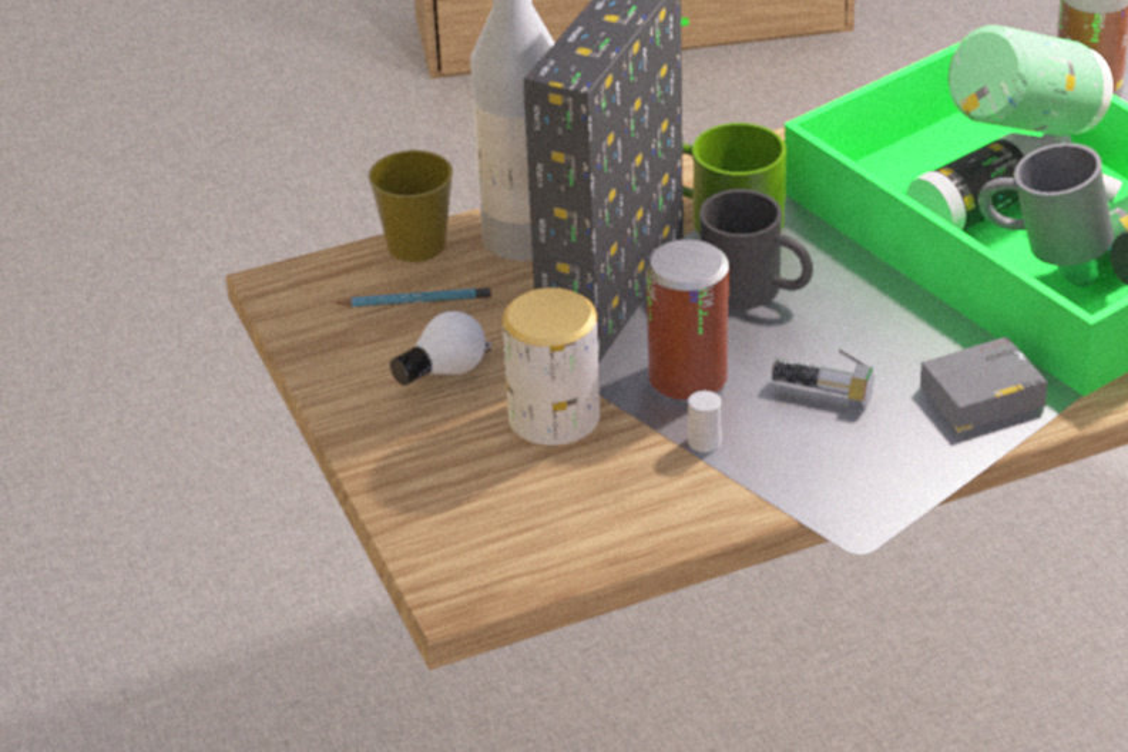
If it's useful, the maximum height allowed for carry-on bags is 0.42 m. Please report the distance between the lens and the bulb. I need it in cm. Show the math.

Real size: about 7.0 cm
Endpoints: (414, 381), (475, 320)
Apparent size = sqrt((475 - 414)^2 + (381 - 320)^2) = 86 px
Focal length: about 2720 px
Depth = focal length * real size / apparent size = 2720 * 7.0 / 86 = 221.4 cm
